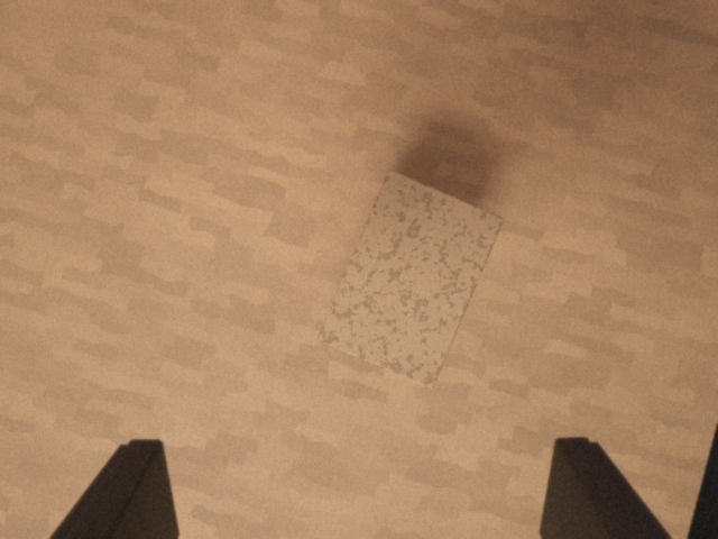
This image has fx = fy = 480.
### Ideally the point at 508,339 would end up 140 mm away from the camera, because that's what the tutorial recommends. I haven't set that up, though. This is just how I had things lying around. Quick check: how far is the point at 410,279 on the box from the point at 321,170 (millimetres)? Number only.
115

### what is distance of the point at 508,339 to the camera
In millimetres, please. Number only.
306

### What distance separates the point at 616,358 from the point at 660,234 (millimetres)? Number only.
85

